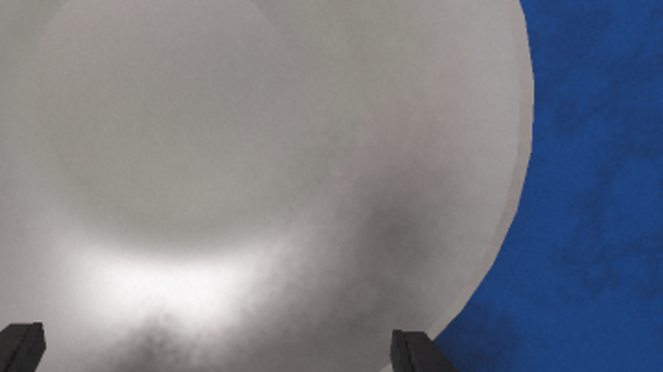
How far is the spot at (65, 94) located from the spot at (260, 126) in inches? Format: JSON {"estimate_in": 2.2}
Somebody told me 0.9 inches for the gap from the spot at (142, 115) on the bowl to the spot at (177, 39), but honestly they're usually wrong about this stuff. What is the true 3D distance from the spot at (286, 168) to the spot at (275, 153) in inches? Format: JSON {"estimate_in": 0.2}
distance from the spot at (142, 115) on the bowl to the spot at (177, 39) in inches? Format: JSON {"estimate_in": 1}
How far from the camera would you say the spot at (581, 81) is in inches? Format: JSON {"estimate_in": 7.7}
